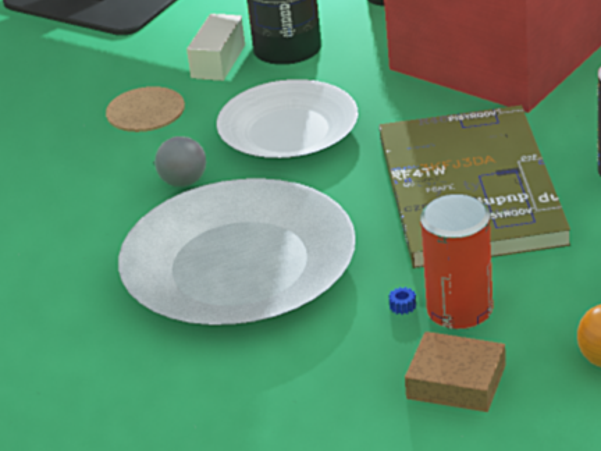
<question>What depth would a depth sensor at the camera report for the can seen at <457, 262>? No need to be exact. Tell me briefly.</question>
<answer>It's roughly 157 centimetres from the lens.</answer>
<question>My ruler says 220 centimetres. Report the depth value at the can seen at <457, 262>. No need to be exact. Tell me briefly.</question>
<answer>Based on your figure, 220 centimetres.</answer>
